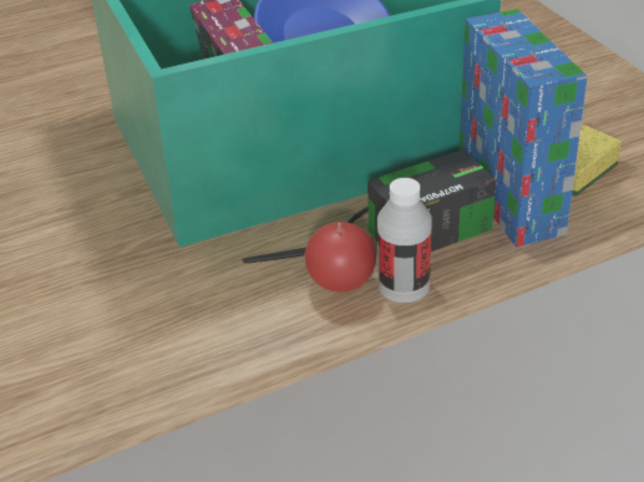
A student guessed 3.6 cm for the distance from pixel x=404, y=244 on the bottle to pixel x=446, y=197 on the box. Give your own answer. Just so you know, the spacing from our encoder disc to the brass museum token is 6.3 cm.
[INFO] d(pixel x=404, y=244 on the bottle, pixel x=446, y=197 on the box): 10.3 cm.
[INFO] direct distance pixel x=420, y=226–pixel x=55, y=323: 39.4 cm.
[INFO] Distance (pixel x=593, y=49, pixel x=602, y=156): 32.1 cm.
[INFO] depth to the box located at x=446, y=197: 115.5 cm.
